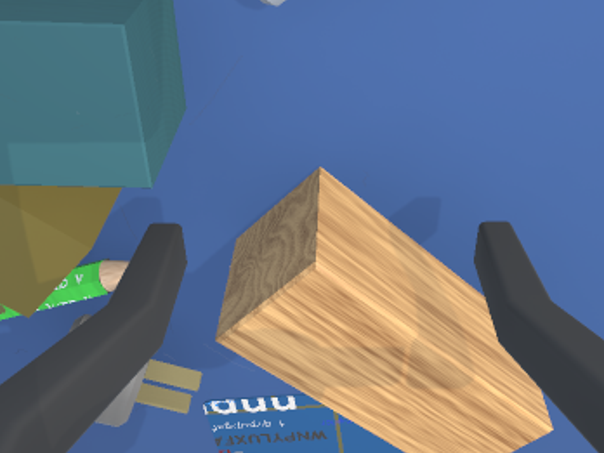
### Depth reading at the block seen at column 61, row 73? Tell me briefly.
Looks like 0.116 m.

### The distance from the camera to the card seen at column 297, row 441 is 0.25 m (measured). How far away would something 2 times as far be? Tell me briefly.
It works out to 0.5 m.

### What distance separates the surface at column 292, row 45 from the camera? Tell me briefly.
It's 0.148 m away.

